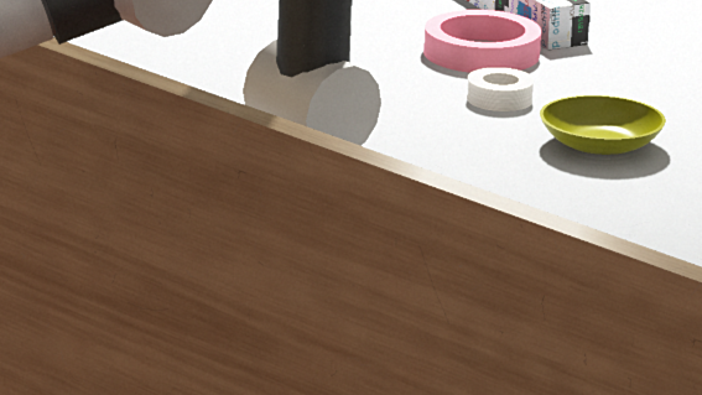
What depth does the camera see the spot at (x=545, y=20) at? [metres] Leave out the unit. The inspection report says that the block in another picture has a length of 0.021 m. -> 3.14
